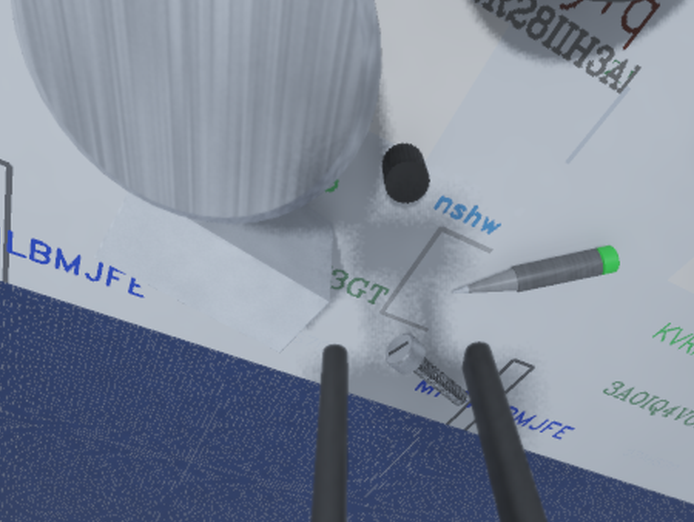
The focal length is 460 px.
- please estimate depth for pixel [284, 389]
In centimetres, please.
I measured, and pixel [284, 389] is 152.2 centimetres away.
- It's 152.2 centimeters, as stated.
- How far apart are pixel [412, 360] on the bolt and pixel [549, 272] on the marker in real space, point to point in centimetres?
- It comes to 9 centimeters.
